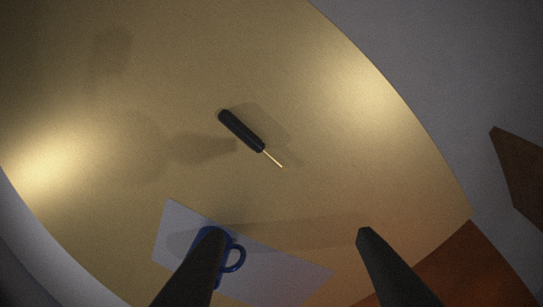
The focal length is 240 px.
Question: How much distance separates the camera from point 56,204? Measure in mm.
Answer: 445

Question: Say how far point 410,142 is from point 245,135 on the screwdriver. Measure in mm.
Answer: 248

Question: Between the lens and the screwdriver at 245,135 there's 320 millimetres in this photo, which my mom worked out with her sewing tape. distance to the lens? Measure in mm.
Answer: 320

